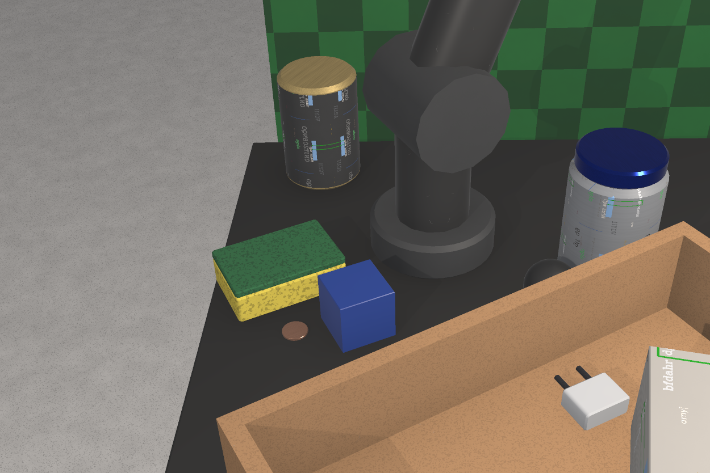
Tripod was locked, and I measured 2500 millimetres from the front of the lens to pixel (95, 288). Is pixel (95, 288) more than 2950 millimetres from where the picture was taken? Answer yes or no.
no
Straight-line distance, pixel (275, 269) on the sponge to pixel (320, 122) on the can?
roughly 194 millimetres
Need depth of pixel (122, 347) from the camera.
roughly 2302 millimetres
